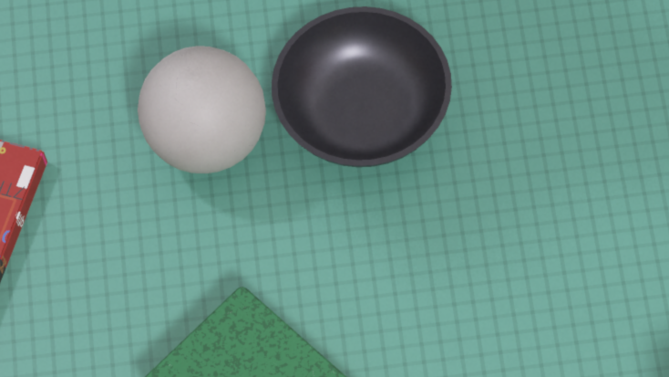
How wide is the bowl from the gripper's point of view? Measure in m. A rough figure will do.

0.09 m.

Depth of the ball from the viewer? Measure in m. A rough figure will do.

0.95 m.

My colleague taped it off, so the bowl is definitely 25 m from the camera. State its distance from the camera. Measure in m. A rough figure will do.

It looks closer to 1.01 m, so I'd double-check that 25 m.

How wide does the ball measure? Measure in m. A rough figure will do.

0.06 m.

